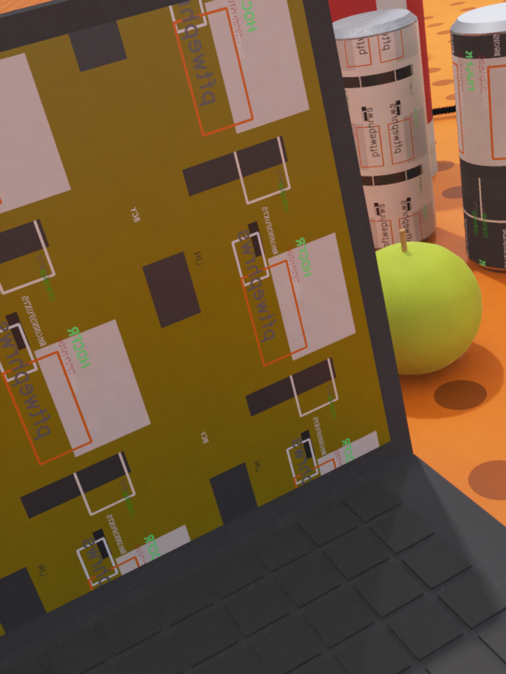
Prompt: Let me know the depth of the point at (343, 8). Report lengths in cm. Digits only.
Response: 53.1

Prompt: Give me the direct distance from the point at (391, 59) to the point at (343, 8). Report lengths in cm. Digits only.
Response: 10.9

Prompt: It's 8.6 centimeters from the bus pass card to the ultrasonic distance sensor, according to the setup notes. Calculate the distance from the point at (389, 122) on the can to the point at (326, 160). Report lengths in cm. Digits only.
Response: 21

